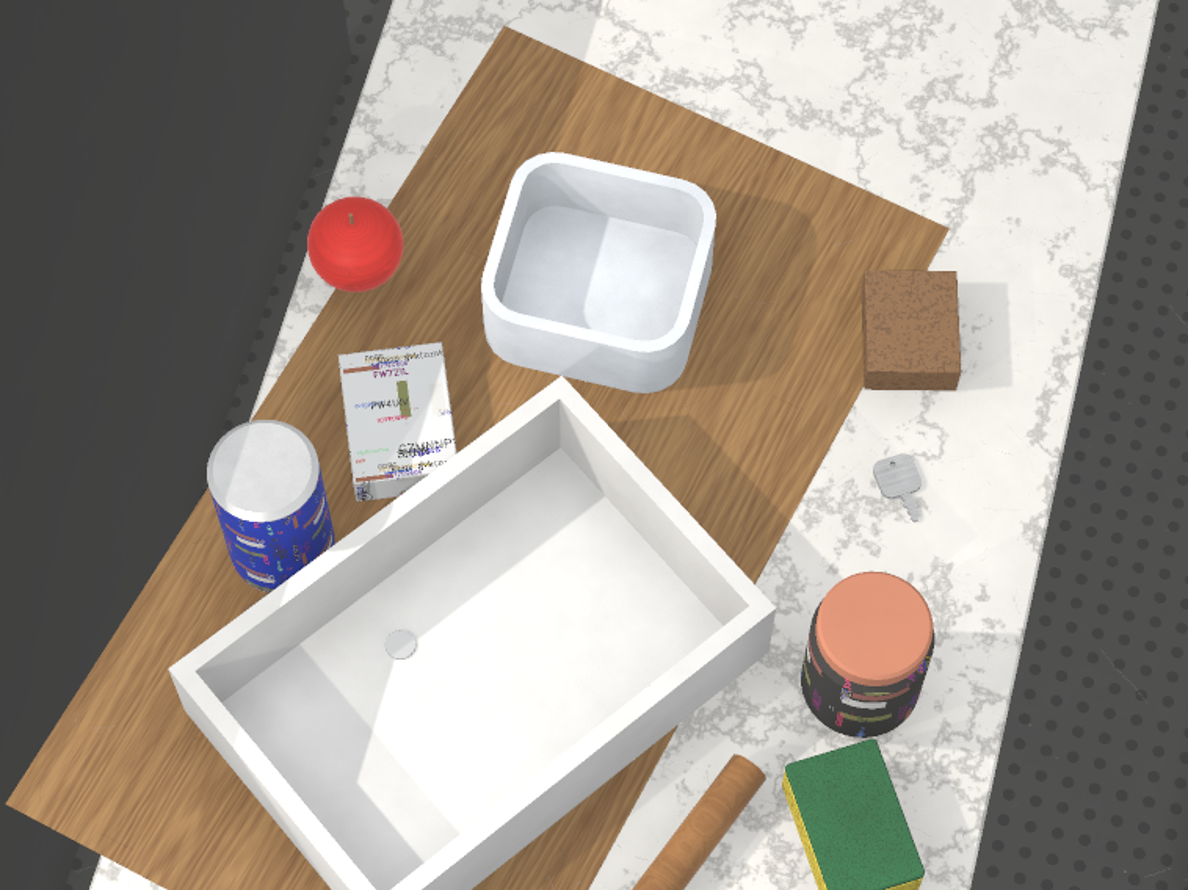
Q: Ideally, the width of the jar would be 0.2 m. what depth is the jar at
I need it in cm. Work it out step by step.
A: Real span ≈ 7.2 cm
Endpoints: (807, 639), (927, 669)
Apparent span = √((927 − 807)² + (669 − 639)²) = 124 px
Focal length ≈ 2820 px
Depth = focal length × real span / apparent span = 2820 × 7.2 / 124 = 163.7 cm
